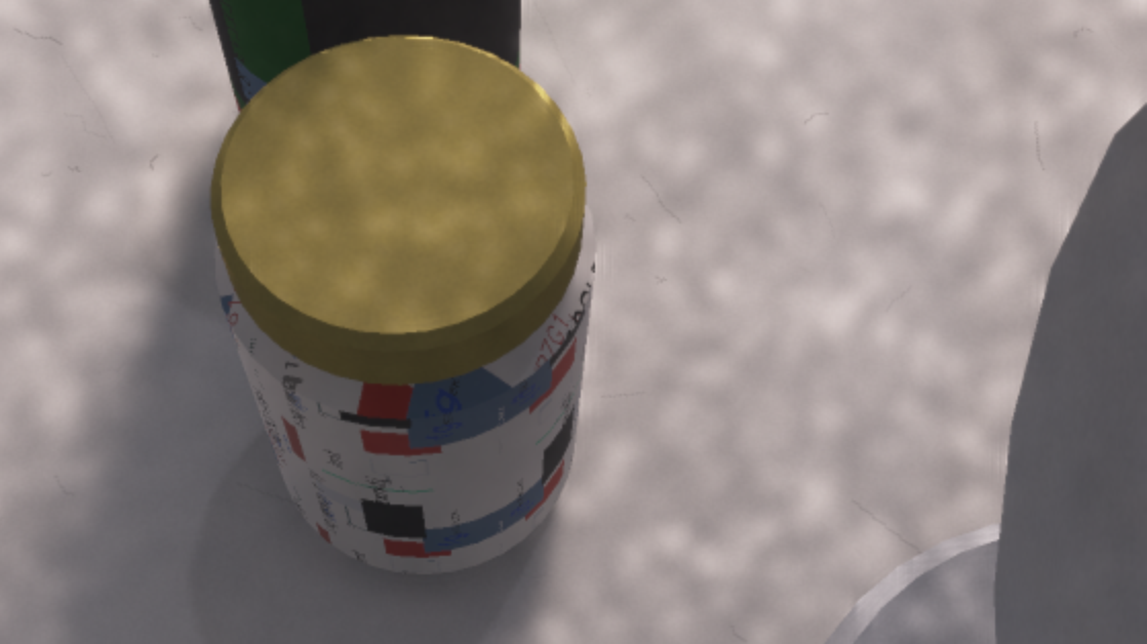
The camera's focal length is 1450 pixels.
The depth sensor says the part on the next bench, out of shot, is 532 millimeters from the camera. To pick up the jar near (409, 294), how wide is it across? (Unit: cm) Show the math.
Depth ≈ 23.6 cm
Endpoints: (227, 317), (591, 292)
Size in the image = sqrt((591 - 227)^2 + (317 - 292)^2) = 365 px
Actual size = depth * size in the image / focal length = 23.6 * 365 / 1450 = 5.9 cm
